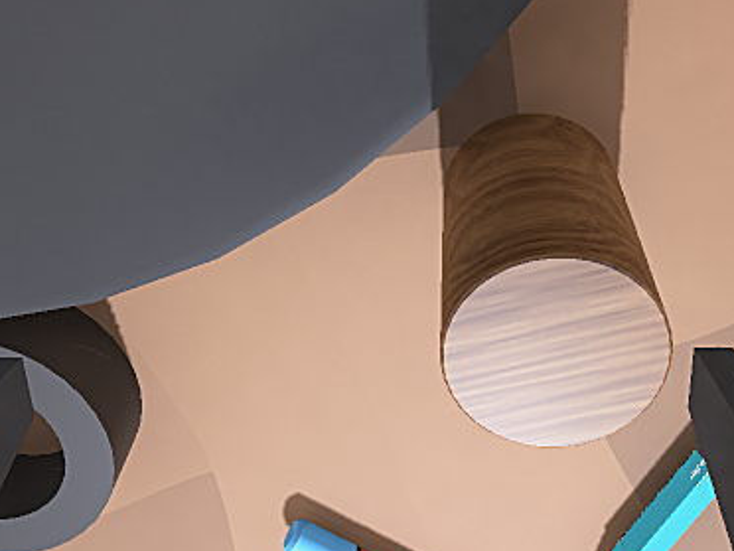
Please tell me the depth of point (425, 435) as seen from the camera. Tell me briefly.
Around 20.7 cm.

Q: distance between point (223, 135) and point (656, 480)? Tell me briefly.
approx 11.4 cm

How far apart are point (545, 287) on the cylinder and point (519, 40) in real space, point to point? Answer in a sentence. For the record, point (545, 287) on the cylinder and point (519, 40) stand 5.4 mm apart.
I think there's been a mix-up: it looks like 5.4 cm, not 5.4 mm.

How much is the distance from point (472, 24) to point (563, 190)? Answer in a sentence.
It's about 2.8 cm.

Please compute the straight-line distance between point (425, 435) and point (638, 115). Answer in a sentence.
It's about 7.8 cm.

